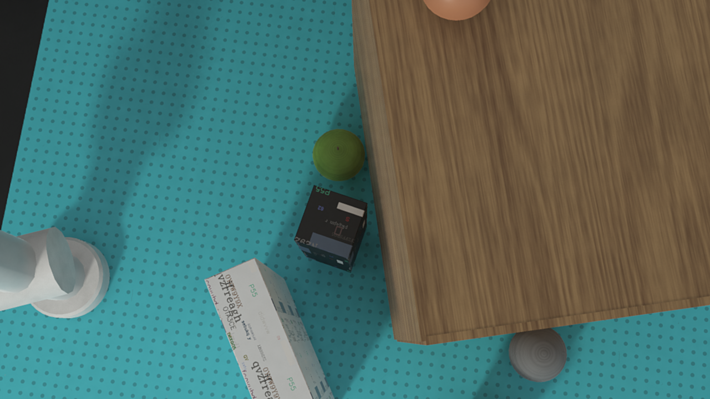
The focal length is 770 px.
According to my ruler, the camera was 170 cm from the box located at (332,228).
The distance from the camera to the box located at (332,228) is 170 cm.
